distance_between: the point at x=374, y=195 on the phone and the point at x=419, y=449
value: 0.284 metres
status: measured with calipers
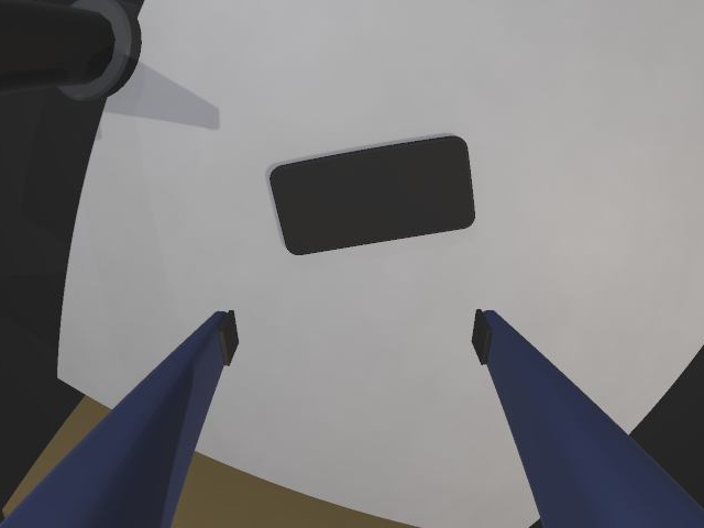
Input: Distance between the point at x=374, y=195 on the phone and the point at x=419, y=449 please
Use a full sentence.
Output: The straight-line distance between the point at x=374, y=195 on the phone and the point at x=419, y=449 is 0.284 metres.
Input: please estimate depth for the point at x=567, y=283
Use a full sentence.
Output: Relative to the camera, the point at x=567, y=283 sits at a depth of 0.354 metres.
